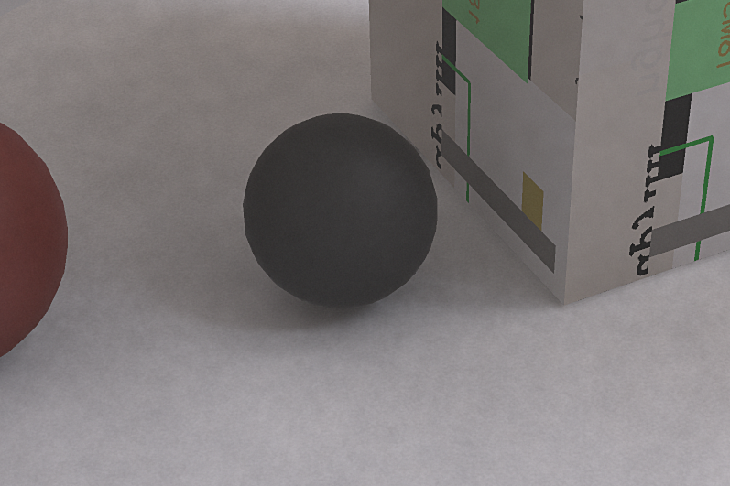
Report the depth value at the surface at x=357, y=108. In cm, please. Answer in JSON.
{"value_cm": 42.3}

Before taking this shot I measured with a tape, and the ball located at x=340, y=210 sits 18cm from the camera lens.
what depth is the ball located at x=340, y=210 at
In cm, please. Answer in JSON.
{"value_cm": 18}

